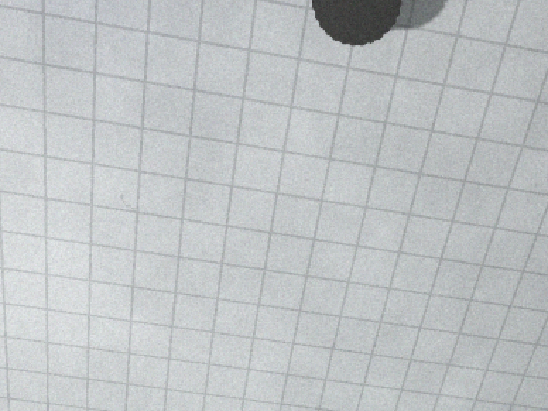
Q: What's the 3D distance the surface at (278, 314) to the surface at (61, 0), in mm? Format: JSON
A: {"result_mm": 127}
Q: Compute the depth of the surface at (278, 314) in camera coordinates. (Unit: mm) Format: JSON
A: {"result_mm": 247}
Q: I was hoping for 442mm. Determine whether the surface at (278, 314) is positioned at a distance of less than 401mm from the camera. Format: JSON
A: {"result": true}
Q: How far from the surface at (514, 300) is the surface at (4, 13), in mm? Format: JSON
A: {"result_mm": 193}
